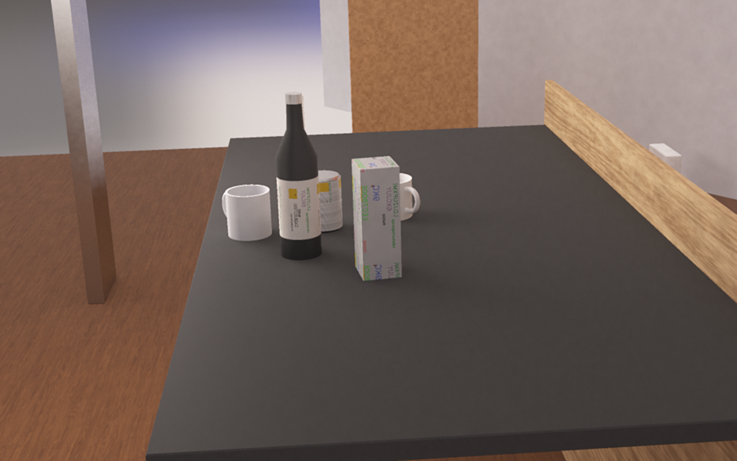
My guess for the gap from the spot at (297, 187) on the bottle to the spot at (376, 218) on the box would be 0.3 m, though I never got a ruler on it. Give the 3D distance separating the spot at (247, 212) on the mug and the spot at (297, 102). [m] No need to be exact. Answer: 0.3 m
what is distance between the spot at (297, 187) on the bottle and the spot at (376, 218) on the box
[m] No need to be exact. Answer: 0.2 m
